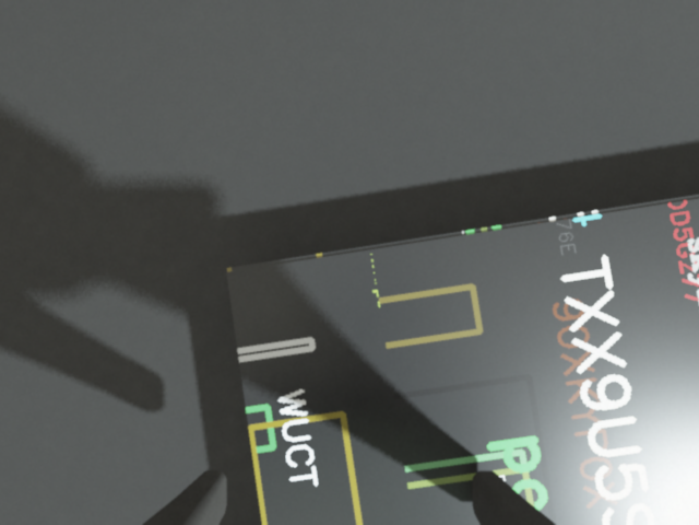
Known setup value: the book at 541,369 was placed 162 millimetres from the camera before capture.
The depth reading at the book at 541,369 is 162 millimetres.
